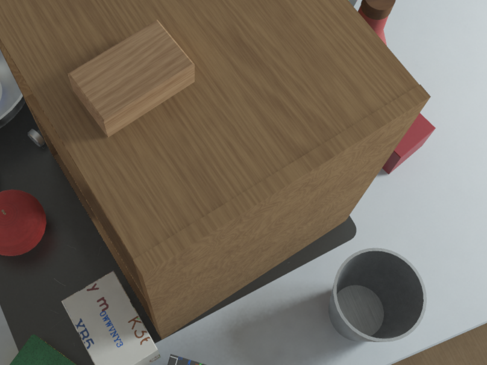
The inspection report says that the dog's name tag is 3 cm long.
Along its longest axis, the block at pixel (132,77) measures 7.9 cm.
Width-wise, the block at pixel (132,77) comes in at 5.3 cm.
